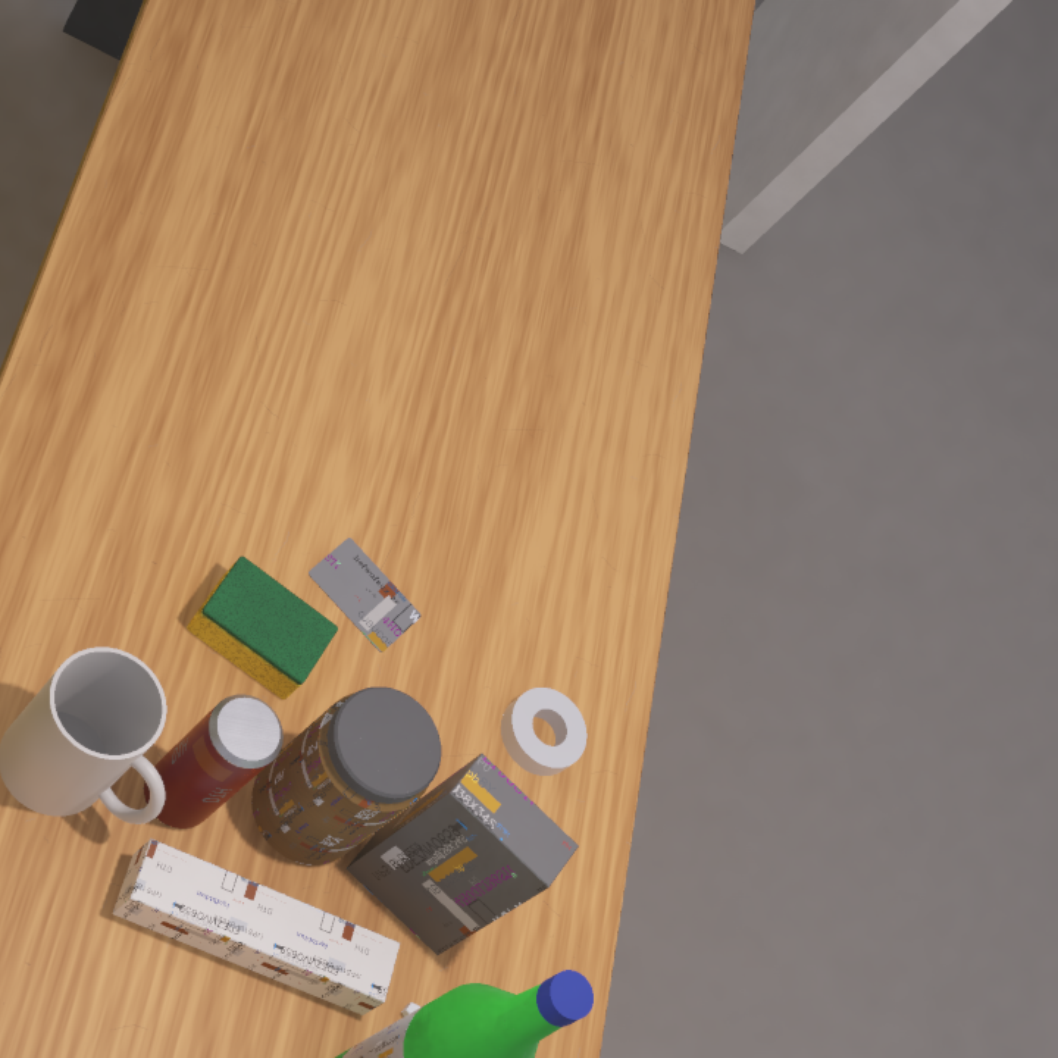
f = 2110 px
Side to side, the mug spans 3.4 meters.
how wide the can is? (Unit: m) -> 0.05 meters
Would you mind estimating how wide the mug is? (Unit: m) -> 3.4 meters can't be right. It looks like about 0.11 meters.
